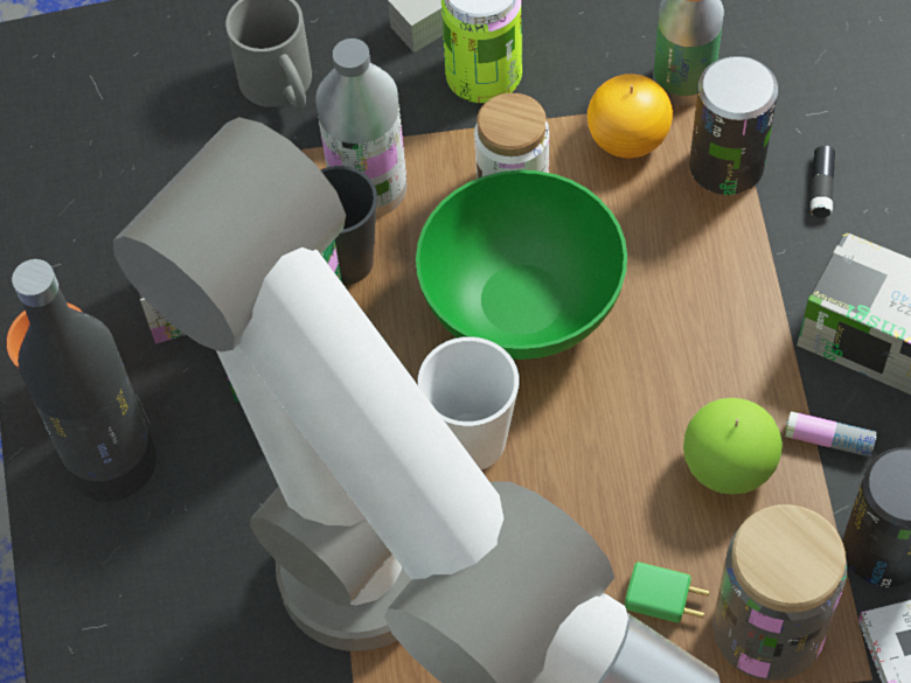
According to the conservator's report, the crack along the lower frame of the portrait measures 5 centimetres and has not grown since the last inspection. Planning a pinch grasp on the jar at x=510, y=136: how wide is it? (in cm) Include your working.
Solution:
Depth ≈ 166.4 cm
Endpoints: (474, 136), (548, 133)
Span in pixels = √((548 − 474)² + (136 − 133)²) = 74 px
Focal length ≈ 1950 px
True span = depth × span in pixels ÷ focal length = 166.4 × 74 ÷ 1950 = 6.3 cm
